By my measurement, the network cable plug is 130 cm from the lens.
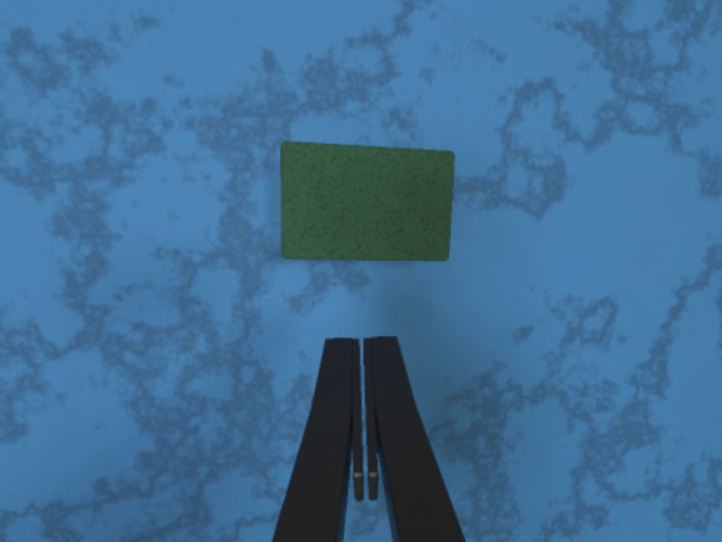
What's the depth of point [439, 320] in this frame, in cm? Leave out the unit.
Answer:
19.6
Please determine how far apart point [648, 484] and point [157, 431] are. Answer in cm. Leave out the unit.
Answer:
33.7
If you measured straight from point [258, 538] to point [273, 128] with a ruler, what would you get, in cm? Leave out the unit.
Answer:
24.5
